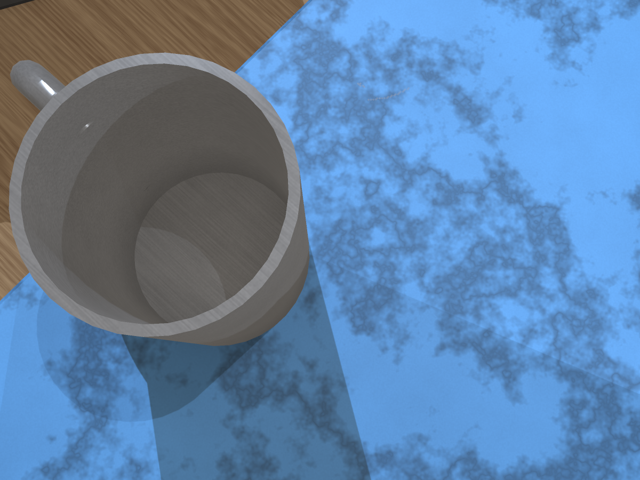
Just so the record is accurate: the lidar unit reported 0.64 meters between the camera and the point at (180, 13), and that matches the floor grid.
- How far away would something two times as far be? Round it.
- That comes to 1.28 meters.
